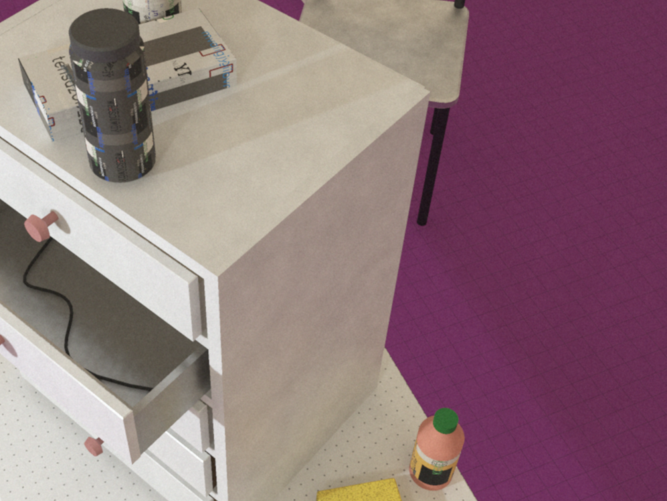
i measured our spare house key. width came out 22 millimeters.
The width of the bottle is 57 millimeters.
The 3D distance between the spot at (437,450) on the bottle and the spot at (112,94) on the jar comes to 655 millimeters.
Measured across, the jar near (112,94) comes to 60 millimeters.
